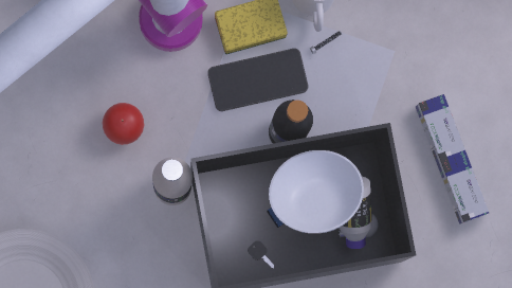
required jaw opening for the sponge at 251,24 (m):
0.07
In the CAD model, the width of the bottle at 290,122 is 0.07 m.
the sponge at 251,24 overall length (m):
0.11
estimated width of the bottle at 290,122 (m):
0.07
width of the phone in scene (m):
0.08
